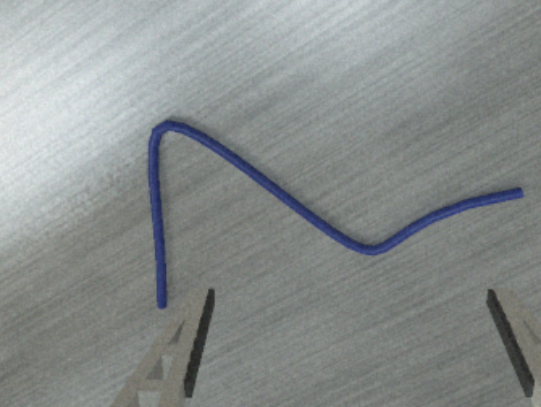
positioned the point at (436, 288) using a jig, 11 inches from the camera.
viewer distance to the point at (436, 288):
11 inches
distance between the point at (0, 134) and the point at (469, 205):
8 inches
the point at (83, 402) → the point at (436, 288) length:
7 inches
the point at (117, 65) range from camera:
9 inches
